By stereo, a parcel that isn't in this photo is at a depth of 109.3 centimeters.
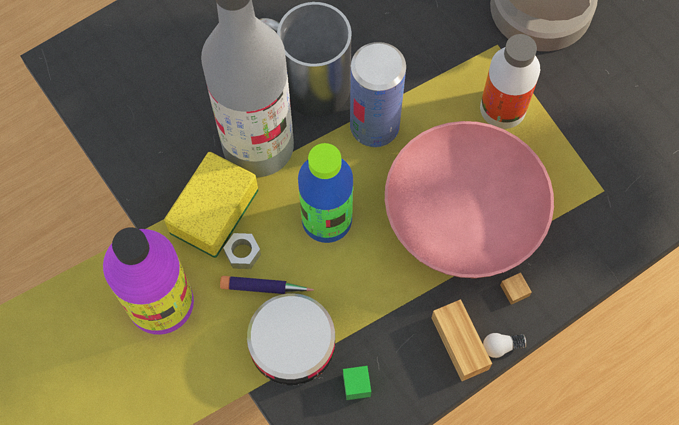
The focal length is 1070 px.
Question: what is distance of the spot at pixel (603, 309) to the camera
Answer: approx. 179.3 centimeters

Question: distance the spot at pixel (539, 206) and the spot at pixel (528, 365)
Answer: approx. 72.3 centimeters

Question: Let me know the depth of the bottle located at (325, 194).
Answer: approx. 99.8 centimeters

